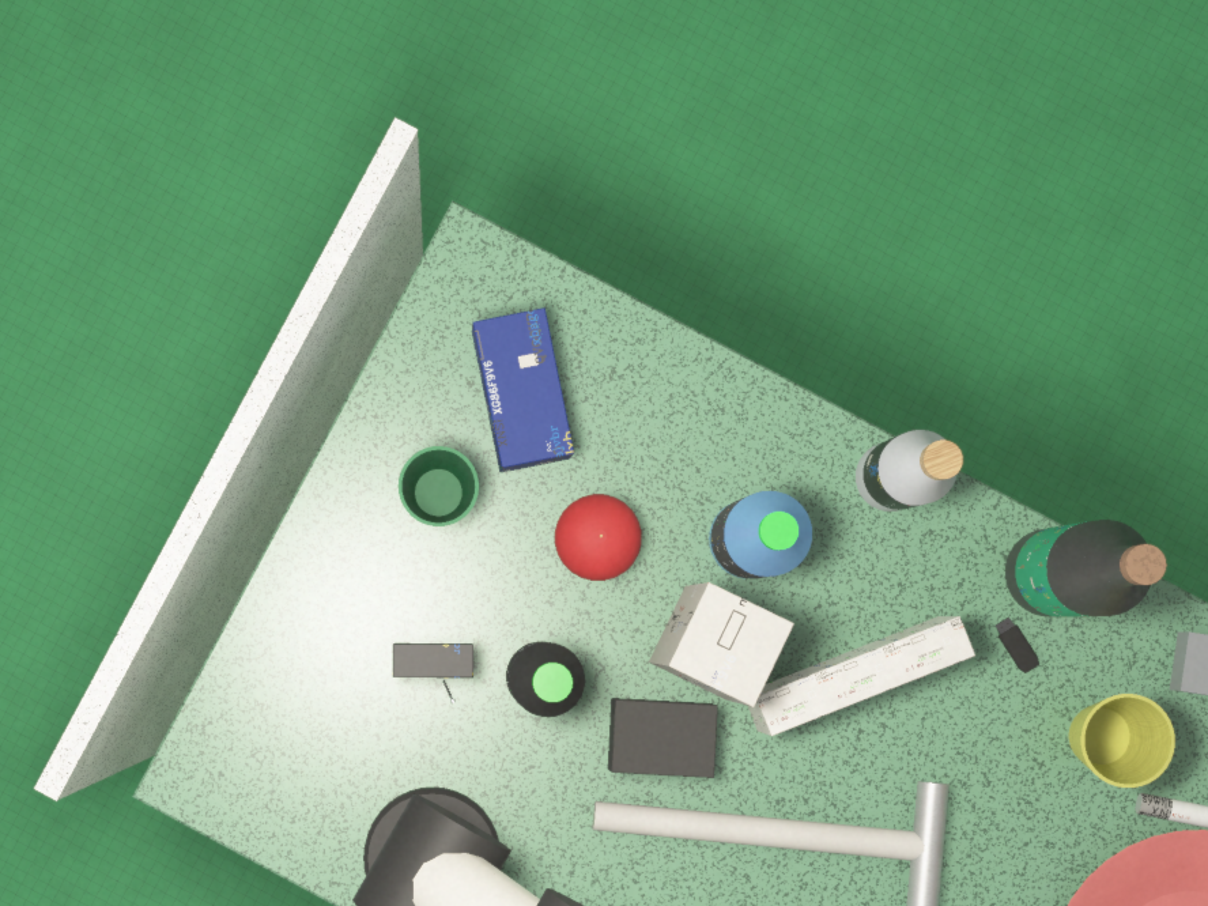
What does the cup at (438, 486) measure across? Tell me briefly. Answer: I'd put it at 7 cm.
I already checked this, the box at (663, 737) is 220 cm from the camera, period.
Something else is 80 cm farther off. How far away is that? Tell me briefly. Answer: Going by the figure you gave, it's 300 cm.
